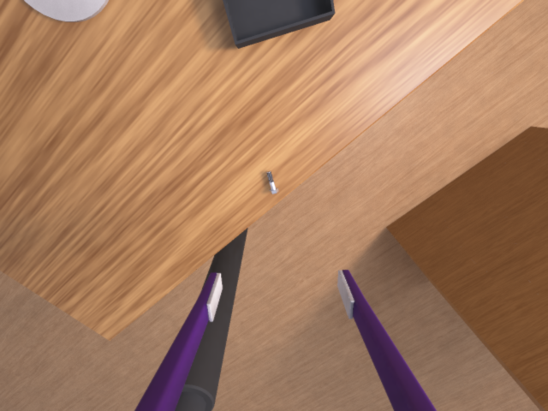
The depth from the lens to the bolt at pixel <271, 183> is 12.2 in.
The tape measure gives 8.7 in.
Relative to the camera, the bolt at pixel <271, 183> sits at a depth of 8.7 in.
